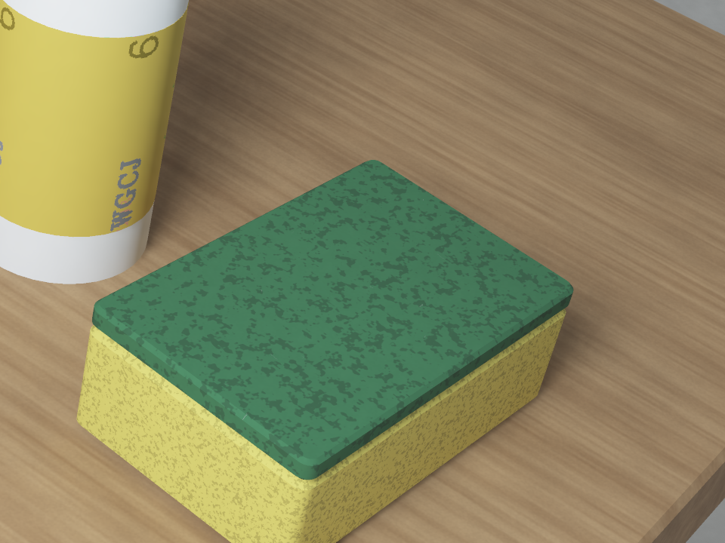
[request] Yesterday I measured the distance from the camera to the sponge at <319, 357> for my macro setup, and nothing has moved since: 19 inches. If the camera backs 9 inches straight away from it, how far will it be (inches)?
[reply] 28 inches
